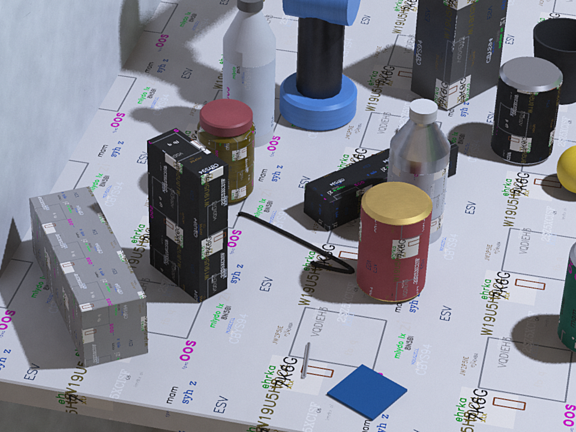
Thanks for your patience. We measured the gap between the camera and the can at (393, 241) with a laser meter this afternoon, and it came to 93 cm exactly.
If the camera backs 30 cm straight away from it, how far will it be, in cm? That comes to 123 cm.
